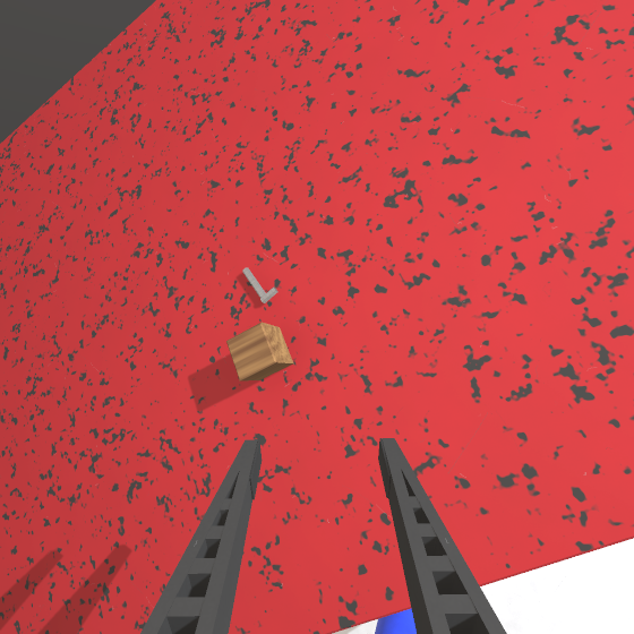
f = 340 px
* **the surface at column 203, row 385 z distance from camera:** 281 mm
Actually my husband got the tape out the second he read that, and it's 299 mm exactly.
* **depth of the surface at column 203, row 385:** 299 mm
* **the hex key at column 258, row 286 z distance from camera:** 290 mm
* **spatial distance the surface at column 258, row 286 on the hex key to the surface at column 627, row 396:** 262 mm
